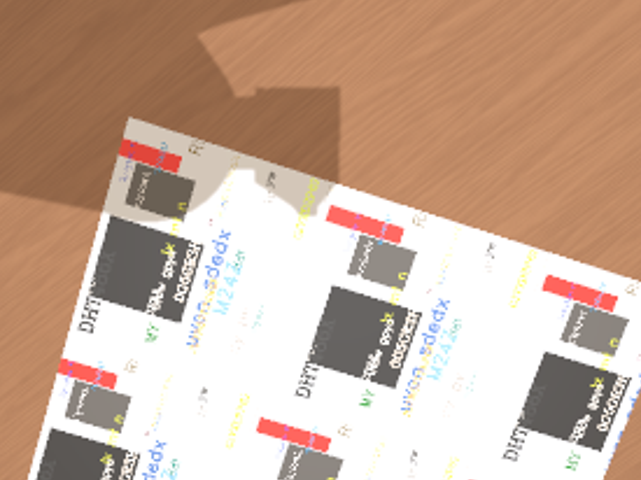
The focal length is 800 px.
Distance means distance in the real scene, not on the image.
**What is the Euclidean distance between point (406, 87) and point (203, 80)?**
Taking depth into account, point (406, 87) and point (203, 80) are 10 cm apart.

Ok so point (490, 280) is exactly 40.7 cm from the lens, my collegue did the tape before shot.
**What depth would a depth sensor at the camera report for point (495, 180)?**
The camera sees point (495, 180) at a depth of 40.1 cm.

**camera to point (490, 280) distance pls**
The camera is separated from point (490, 280) by 40.7 cm.

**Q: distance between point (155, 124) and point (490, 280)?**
The distance from point (155, 124) to point (490, 280) is 18.3 cm.

